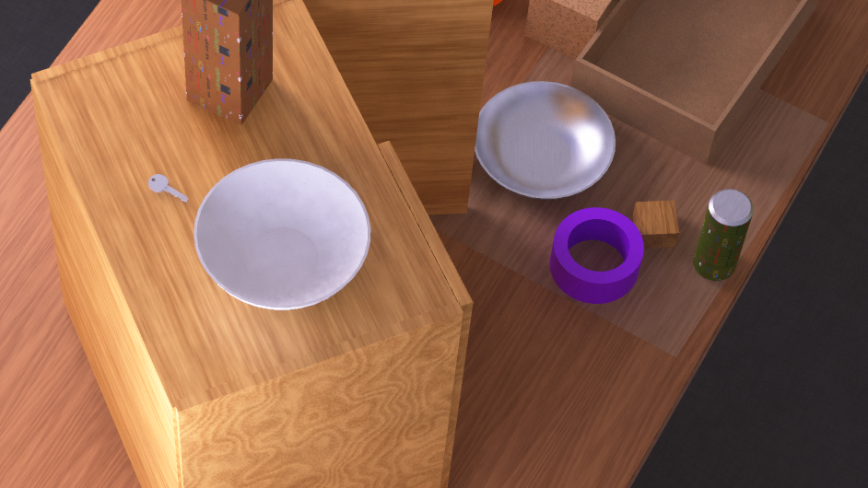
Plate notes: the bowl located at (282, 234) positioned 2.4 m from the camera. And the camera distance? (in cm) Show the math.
Distance from the camera ≈ 240.0 cm (from the question)
Answer: 240.0 cm
